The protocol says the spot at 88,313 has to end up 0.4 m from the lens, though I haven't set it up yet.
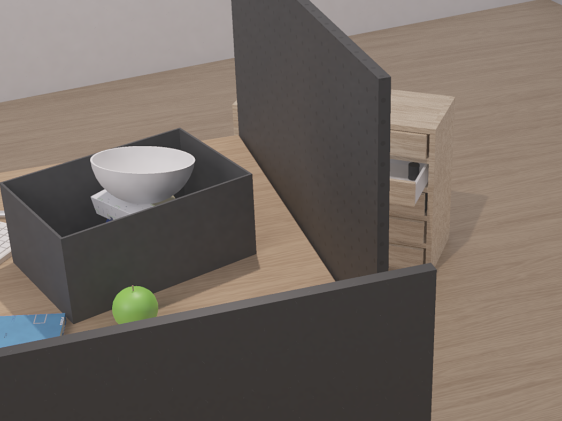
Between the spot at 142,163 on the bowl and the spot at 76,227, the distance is 0.2 m.
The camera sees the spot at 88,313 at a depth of 1.9 m.
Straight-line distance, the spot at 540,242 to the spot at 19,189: 2.2 m.
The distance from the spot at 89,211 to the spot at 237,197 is 0.3 m.
